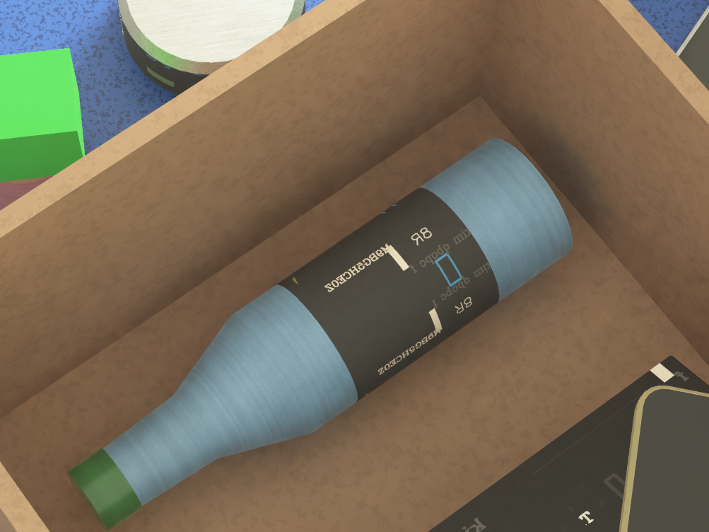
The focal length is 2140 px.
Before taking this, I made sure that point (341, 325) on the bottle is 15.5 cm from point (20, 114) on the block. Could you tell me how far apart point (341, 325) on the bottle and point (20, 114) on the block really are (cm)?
15.5
